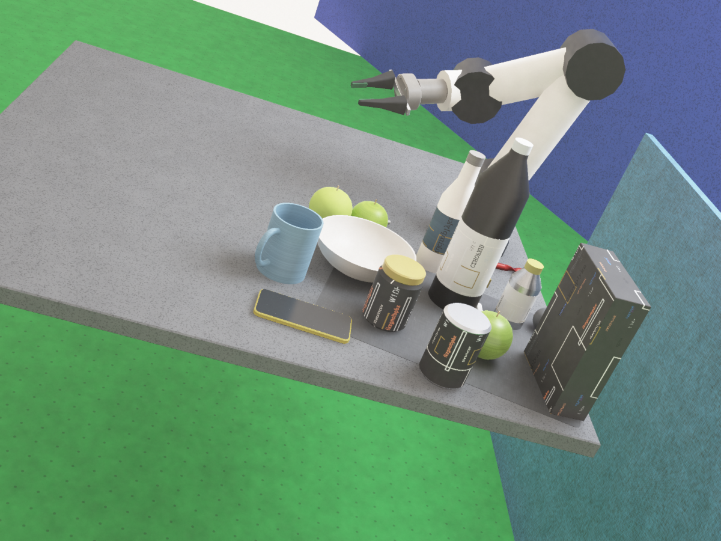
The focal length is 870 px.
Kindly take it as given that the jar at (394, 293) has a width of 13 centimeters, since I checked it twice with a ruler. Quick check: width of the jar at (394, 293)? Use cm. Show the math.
Actual size ≈ 13.0 cm (as stated)
No estimate is needed, so the answer is 13.0 cm.
